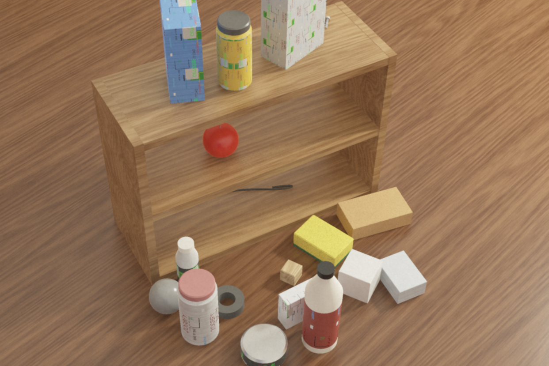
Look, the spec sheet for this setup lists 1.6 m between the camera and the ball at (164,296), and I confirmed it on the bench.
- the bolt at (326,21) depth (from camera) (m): 1.66
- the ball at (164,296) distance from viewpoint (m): 1.6
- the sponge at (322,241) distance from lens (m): 1.72
